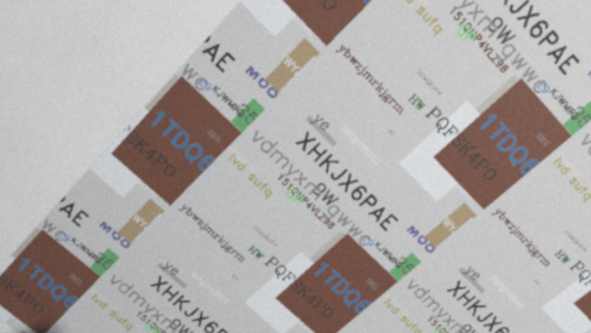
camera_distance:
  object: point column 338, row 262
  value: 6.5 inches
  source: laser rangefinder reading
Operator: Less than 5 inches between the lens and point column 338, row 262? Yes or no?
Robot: no
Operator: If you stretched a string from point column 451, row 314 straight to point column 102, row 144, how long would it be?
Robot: I get 5.5 inches.
